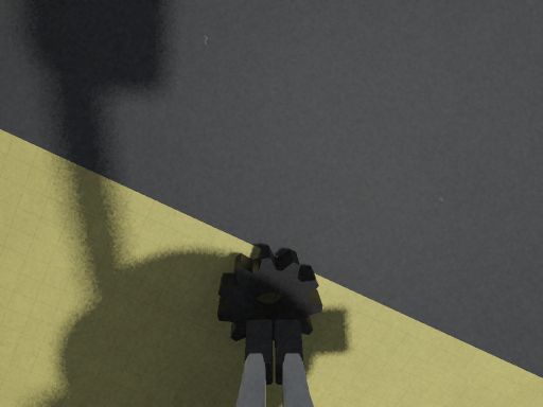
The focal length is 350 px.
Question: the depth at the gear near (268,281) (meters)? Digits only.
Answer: 0.127

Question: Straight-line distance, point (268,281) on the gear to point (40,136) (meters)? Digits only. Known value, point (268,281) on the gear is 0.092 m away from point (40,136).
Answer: 0.092

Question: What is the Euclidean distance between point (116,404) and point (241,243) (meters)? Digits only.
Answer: 0.092

